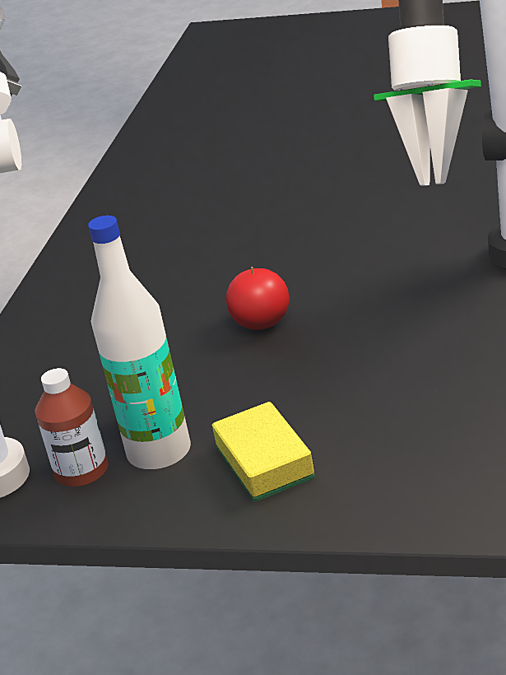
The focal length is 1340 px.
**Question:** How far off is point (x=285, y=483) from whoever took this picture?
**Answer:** approx. 145 centimetres

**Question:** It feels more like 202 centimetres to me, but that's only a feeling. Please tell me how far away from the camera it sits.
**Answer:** approx. 145 centimetres

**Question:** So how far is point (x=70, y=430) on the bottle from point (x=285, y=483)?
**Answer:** approx. 24 centimetres

